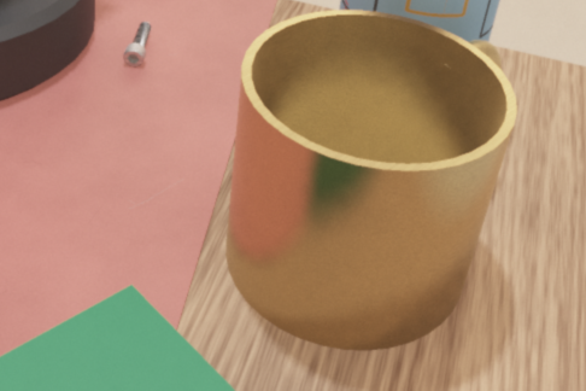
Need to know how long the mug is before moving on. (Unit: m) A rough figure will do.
about 0.11 m
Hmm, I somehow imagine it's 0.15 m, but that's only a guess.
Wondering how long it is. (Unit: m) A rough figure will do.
about 0.11 m
